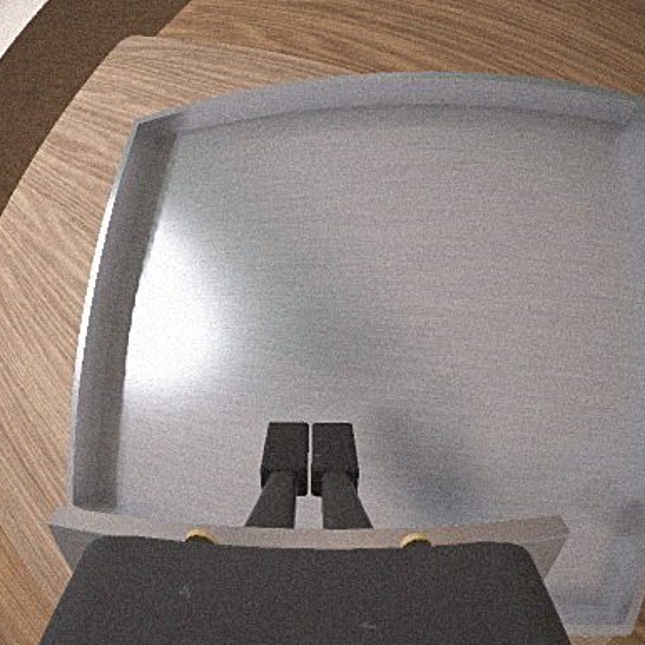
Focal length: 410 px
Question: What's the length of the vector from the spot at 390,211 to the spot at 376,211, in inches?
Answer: about 0.3in

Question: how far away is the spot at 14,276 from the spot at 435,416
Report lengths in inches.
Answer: about 13.9in

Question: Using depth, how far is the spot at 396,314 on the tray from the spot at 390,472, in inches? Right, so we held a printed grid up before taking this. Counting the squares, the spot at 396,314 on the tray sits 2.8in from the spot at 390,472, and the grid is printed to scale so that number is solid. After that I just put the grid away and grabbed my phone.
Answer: 2.8in

